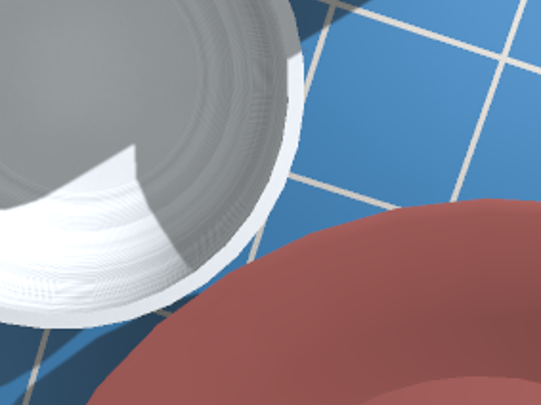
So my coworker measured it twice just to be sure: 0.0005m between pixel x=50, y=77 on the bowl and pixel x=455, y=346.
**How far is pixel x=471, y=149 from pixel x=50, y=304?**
0.093m

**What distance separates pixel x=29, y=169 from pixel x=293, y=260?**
0.06m

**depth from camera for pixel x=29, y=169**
0.251m

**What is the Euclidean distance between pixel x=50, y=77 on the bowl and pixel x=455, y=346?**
It looks closer to 0.102m, so I'd double-check that 0.0005m.

